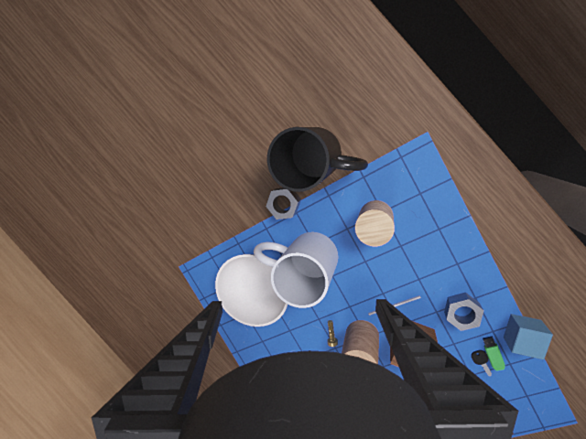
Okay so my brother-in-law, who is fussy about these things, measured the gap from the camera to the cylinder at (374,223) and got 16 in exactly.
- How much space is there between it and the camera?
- 16 in
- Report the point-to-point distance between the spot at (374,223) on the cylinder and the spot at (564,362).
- 12.3 in
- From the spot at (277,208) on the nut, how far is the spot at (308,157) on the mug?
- 3.2 in
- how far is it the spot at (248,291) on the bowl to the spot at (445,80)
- 37.6 in
